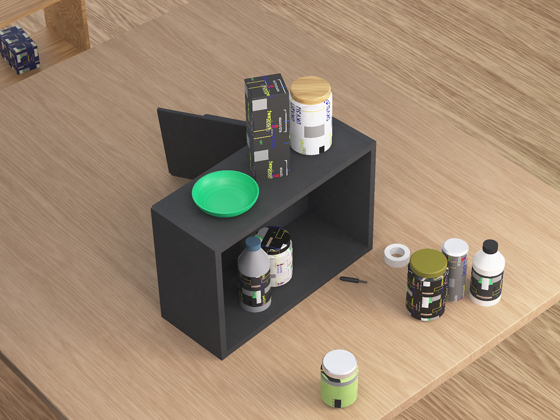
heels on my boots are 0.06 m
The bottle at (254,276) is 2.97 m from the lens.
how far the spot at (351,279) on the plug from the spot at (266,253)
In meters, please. 0.24
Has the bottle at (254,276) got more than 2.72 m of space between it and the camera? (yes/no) Yes
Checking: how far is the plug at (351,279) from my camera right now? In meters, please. 3.12
